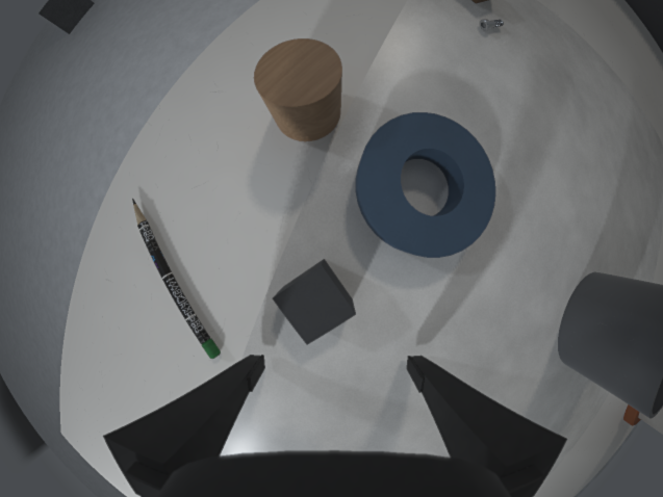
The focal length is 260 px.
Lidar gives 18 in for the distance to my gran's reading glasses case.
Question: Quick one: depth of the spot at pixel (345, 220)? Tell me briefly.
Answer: Around 5.2 in.

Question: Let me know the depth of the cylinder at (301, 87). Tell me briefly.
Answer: Depth: 3.5 in.

